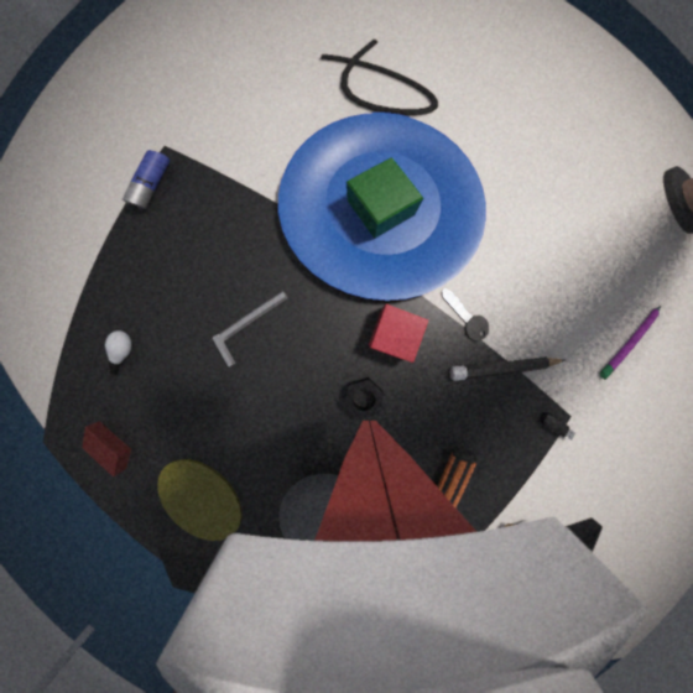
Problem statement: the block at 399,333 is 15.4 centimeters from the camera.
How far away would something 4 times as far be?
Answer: That would be 61.6 centimeters.
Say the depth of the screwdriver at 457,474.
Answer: That's 16.5 centimeters.
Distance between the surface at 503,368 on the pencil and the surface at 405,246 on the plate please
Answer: 9.3 centimeters
